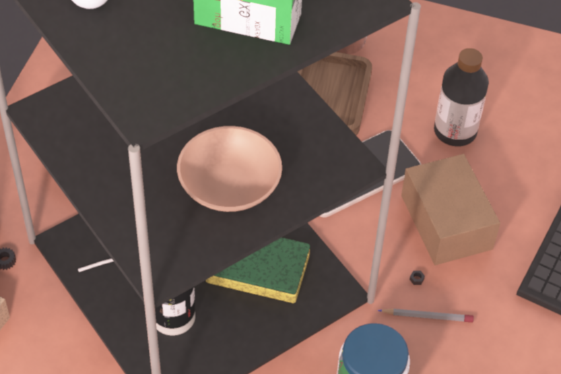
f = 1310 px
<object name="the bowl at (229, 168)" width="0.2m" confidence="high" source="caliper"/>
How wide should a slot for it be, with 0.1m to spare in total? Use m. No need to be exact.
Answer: 0.3m
